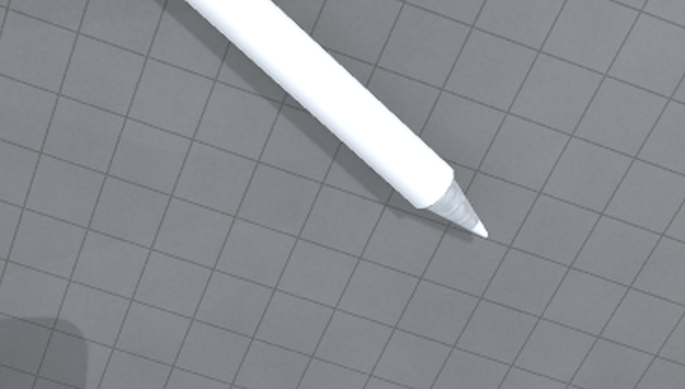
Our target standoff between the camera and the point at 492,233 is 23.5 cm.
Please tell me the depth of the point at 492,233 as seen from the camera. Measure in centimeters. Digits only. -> 19.8
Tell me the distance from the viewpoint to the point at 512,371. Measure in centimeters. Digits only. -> 21.5
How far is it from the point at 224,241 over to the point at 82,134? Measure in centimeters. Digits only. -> 3.4
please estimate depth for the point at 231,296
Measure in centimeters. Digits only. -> 20.4
